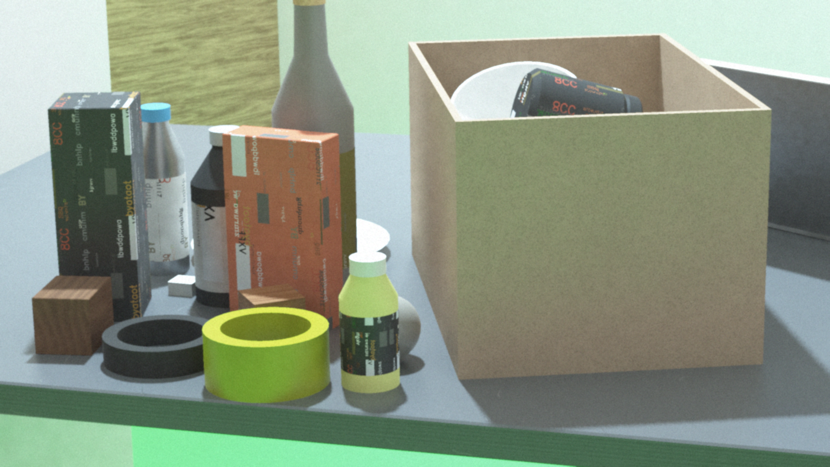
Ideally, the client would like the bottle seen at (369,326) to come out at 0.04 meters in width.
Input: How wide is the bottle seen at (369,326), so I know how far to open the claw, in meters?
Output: That'd be about 0.05 meters.
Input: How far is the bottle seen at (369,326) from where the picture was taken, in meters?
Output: Roughly 1.55 meters.
